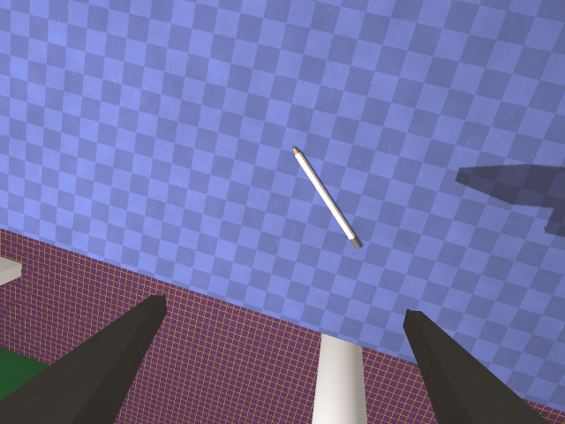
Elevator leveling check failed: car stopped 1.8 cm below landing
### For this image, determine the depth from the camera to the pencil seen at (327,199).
approximately 39.6 cm

